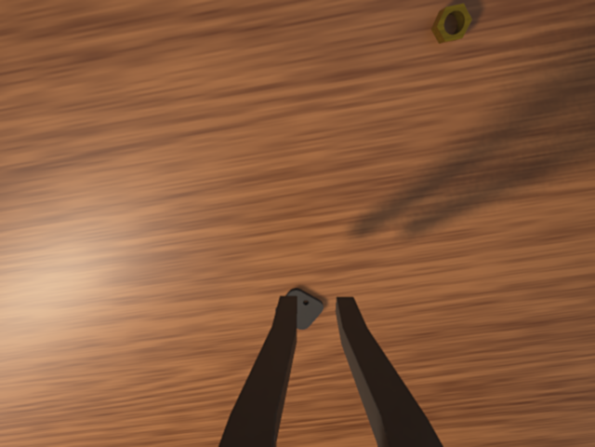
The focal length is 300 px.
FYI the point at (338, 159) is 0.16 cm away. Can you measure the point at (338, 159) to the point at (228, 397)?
Somewhere around 0.194 m.
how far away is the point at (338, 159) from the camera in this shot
It looks closer to 0.159 m, so I'd double-check that 0.16 cm.
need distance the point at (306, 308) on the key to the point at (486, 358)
I'd say 0.137 m.
